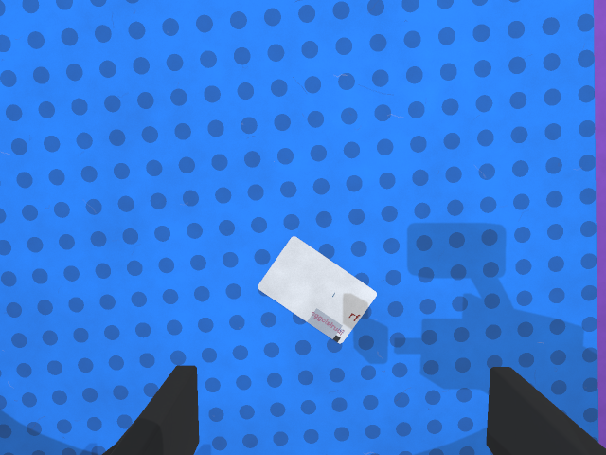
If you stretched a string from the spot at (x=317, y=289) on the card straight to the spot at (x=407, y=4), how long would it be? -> 9.2 in
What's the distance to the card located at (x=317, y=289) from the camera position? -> 11.6 in
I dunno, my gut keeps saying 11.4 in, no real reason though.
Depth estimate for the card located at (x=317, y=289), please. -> 11.6 in
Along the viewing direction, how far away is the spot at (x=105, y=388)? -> 12 in
